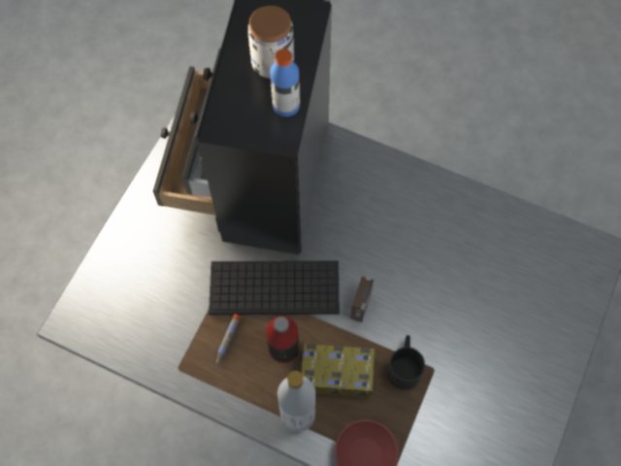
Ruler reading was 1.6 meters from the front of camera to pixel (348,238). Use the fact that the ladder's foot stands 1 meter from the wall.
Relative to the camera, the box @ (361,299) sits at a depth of 1.5 meters.
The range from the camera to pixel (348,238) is 1.6 meters.
